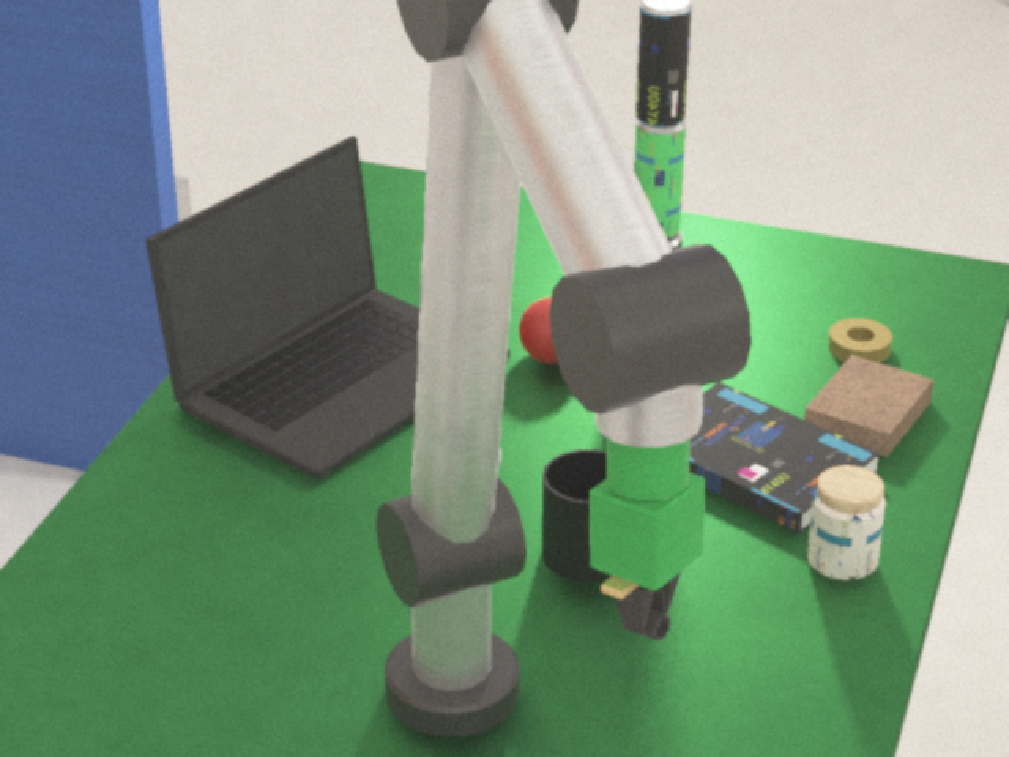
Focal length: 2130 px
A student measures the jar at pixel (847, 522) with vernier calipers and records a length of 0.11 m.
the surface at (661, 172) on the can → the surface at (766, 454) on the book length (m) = 0.32
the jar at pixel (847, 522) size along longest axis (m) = 0.11
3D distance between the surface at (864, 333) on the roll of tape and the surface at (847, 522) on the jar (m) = 0.45
